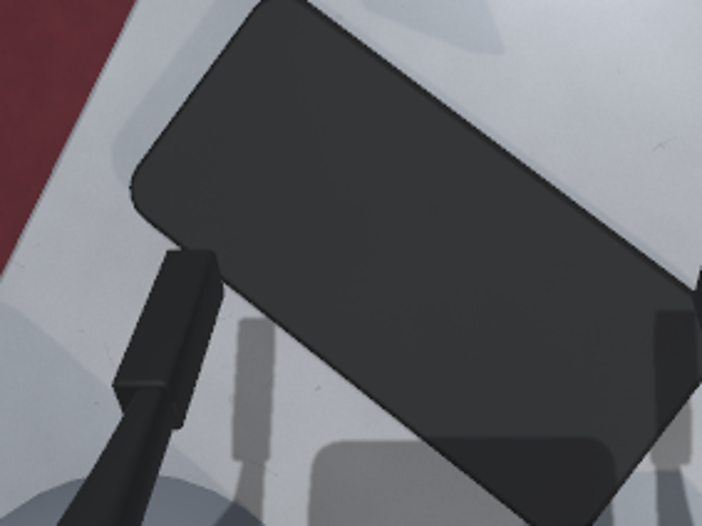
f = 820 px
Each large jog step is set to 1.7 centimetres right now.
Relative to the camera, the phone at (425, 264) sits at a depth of 20.2 centimetres.
